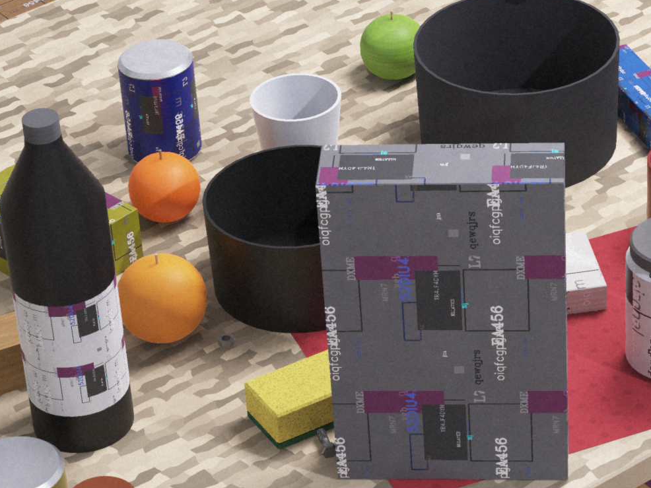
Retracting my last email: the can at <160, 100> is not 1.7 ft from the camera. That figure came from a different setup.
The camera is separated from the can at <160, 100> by 8.6 ft.
